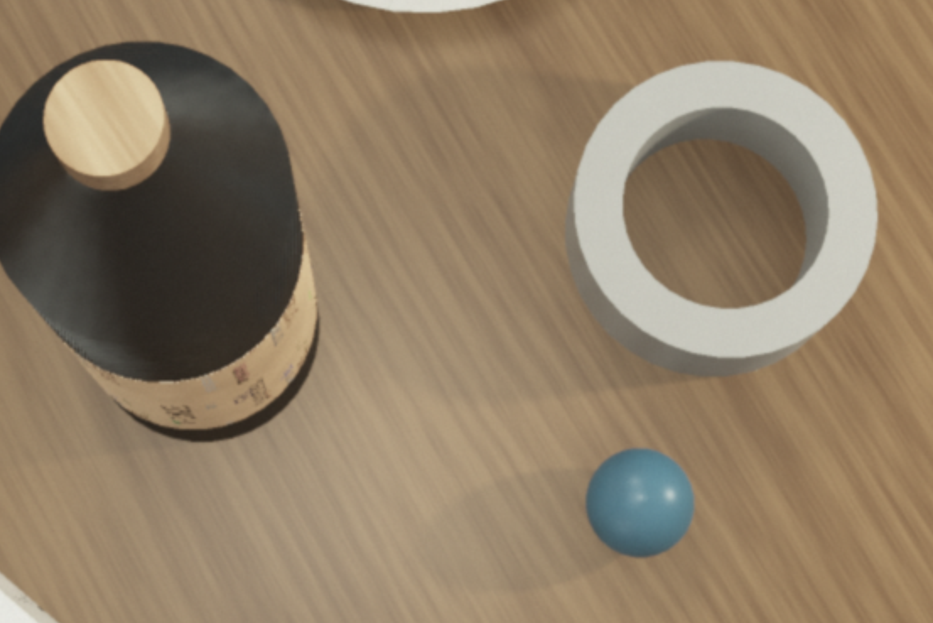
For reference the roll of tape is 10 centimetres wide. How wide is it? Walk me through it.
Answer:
Real size ~ 10.0 cm (given)
Answer: 10.0 cm
